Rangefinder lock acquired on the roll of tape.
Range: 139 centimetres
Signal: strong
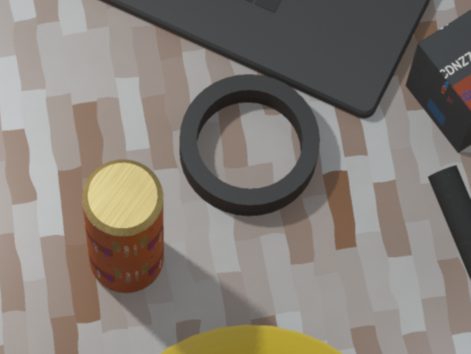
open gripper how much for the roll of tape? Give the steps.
Depth ≈ 139.0 cm (as stated)
Opposite edges: (179, 145), (318, 145)
Apparent size = 318 - 179 = 139 px
Focal length ≈ 1950 px
Real size = depth * apparent size / focal length = 139.0 * 139 / 1950 = 9.9 cm
